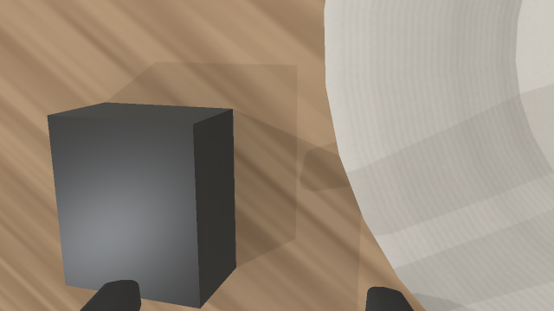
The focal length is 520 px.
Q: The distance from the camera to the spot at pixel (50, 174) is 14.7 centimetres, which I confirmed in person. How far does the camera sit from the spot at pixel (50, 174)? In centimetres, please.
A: 14.7 centimetres
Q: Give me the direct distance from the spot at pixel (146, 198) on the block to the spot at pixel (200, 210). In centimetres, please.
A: 1.2 centimetres
